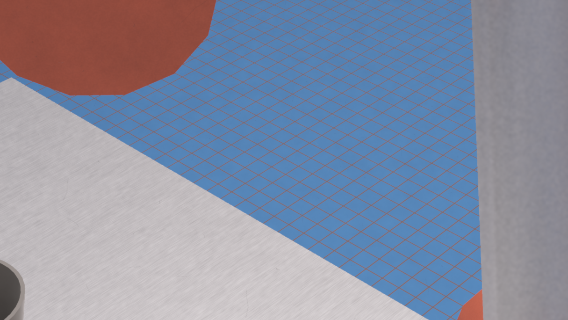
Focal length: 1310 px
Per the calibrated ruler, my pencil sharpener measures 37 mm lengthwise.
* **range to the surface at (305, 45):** 3157 mm
